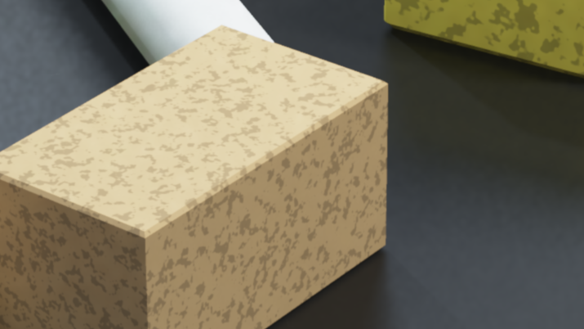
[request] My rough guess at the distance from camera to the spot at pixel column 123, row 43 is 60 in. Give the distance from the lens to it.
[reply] 27.7 in
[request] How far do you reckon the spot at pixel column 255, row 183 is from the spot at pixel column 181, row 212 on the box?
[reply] 0.9 in
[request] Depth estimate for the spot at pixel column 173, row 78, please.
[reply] 23.8 in
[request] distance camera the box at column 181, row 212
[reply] 22.1 in
